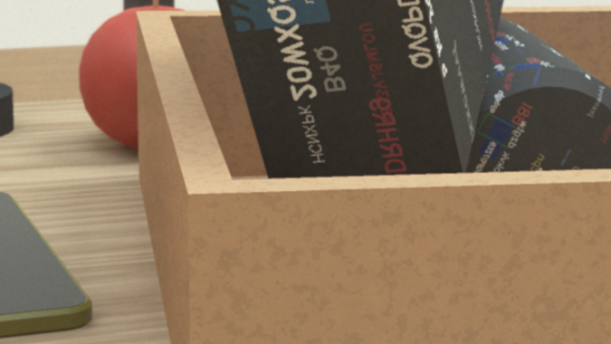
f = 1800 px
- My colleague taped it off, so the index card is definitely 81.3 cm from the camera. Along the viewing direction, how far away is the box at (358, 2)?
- about 55.2 cm
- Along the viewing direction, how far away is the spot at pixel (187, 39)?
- about 77.7 cm
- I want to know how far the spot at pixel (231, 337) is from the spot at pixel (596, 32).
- about 34.6 cm
